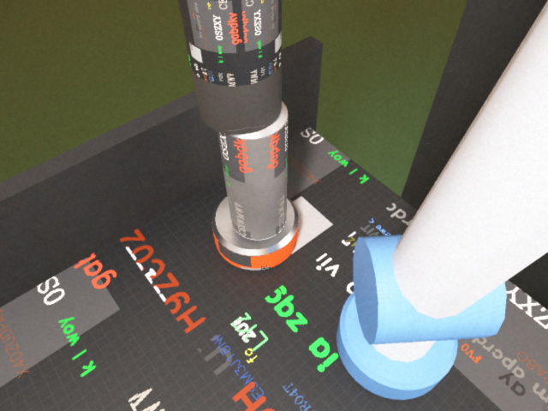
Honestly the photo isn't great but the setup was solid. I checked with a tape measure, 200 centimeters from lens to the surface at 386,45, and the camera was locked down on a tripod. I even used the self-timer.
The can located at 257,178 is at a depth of 33.8 centimeters.
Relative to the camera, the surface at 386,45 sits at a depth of 200 centimeters.
